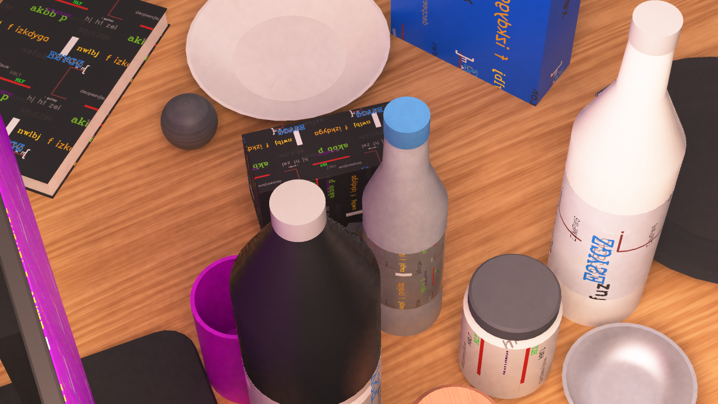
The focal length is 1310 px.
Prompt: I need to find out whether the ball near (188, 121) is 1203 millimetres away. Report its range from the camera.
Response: 1074 millimetres

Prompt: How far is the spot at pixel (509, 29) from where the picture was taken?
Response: 1080 millimetres

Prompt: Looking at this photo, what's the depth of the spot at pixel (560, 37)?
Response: 1096 millimetres

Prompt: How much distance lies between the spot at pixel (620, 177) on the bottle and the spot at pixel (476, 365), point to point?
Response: 183 millimetres

